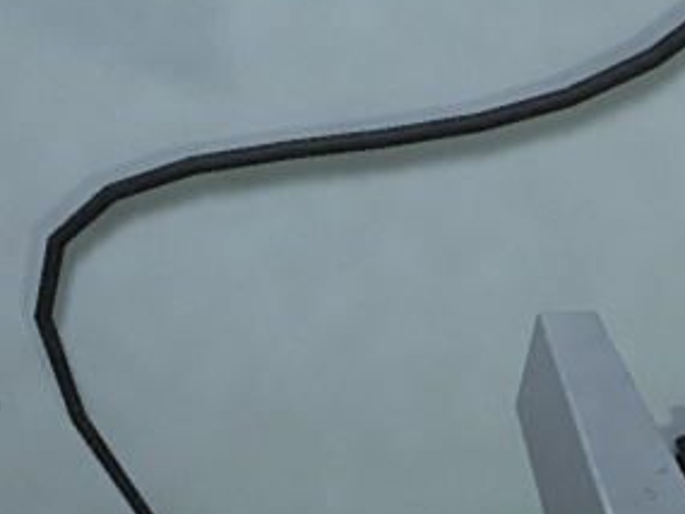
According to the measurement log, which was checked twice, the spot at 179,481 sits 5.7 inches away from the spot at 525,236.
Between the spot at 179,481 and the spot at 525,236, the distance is 5.7 inches.
